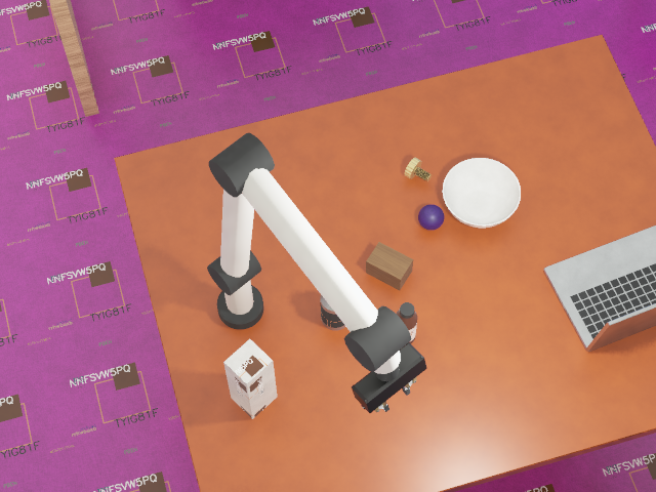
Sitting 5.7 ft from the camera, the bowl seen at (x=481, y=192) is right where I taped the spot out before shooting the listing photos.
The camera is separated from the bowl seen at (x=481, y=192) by 5.7 ft.
